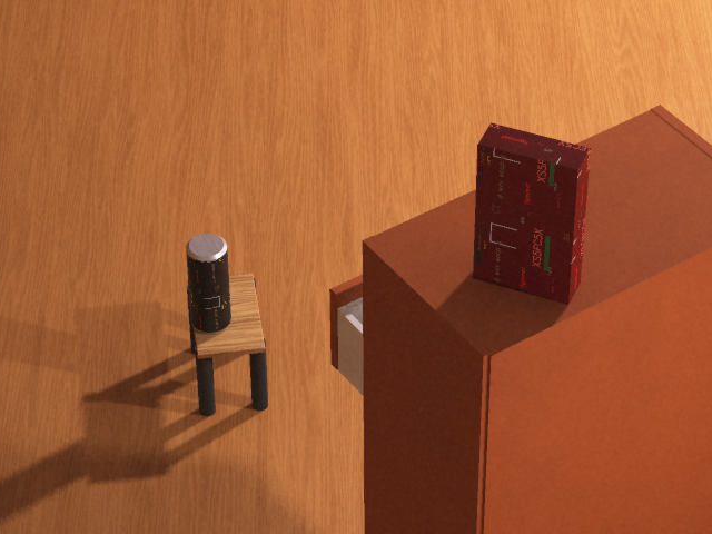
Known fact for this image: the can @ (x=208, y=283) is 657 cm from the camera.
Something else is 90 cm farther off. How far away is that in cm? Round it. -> 747 cm
